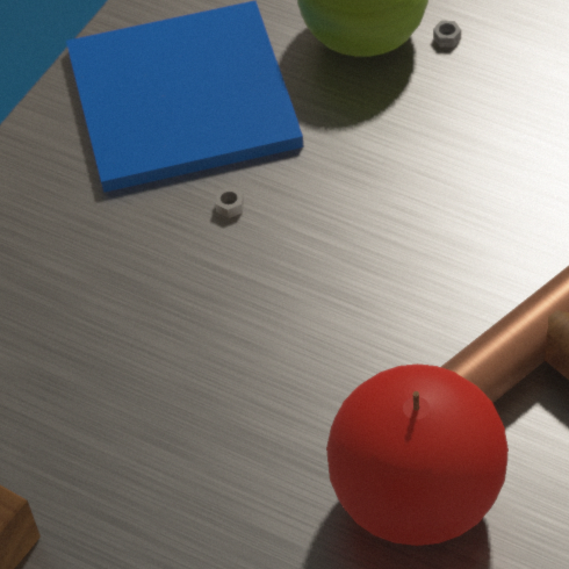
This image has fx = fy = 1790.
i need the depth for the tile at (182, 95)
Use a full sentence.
The depth of the tile at (182, 95) is 90.3 centimetres.
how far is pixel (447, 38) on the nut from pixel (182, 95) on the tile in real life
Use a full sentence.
A straight line from pixel (182, 95) on the tile to pixel (447, 38) on the nut would be 14 centimetres long.
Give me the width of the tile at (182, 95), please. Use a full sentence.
Edge to edge, the tile at (182, 95) spans 10.1 centimetres.
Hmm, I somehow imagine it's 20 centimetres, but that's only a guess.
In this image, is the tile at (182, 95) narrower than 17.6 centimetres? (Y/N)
Y
